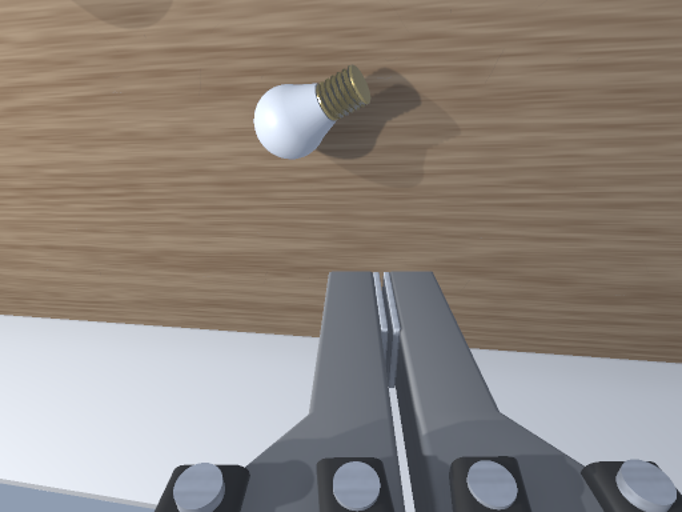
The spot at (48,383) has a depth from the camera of 21 in.
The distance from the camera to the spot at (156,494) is 16 in.
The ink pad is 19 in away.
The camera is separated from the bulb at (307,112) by 10 in.
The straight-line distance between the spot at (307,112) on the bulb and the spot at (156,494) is 16 in.
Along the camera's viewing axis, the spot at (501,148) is 12 in out.
